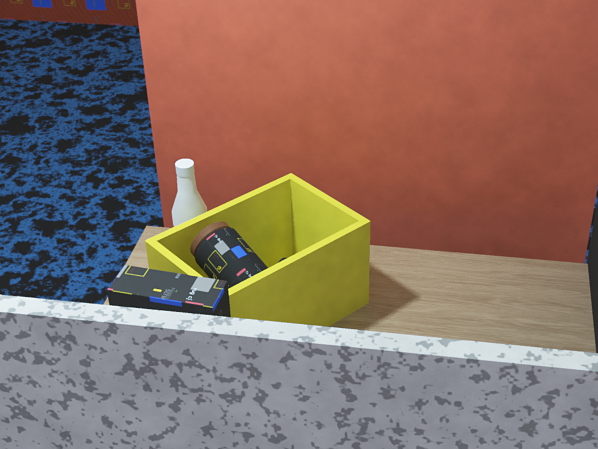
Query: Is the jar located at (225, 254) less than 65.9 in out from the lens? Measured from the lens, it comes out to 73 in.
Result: nope
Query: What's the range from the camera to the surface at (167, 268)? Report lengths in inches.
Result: approximately 73.7 in
